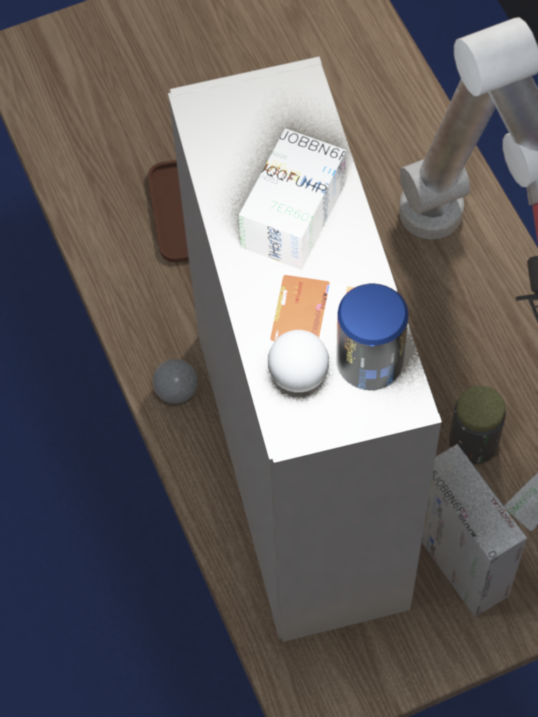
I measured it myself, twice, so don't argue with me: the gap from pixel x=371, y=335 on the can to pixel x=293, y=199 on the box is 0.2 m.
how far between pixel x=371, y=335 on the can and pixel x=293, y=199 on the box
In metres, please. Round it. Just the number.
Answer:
0.2
